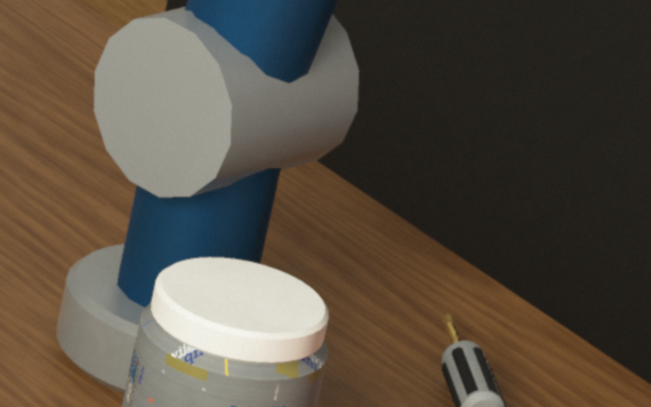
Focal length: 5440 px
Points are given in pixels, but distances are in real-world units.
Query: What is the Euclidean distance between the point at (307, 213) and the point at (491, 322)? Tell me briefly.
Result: Roughly 13 cm.
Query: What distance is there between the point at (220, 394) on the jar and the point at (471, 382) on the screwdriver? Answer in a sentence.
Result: My estimate is 21 cm.
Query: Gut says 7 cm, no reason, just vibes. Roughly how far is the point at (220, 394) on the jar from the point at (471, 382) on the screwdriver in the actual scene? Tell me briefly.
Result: 21 cm or so.
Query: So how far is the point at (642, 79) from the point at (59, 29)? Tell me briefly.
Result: Roughly 36 cm.
